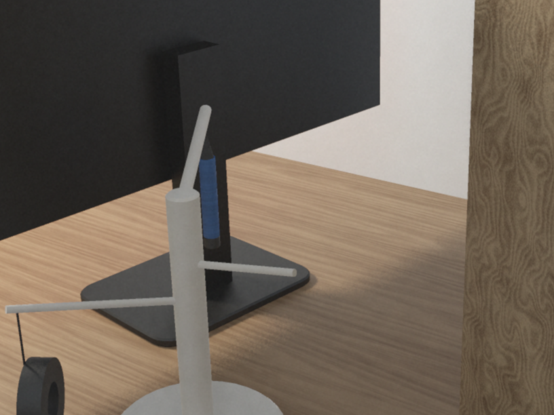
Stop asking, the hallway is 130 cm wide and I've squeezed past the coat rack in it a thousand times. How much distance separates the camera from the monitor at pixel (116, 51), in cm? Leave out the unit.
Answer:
100.9
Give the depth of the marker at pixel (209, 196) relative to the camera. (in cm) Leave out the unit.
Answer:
97.4
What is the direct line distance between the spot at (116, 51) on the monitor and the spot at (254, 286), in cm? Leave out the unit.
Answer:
30.9
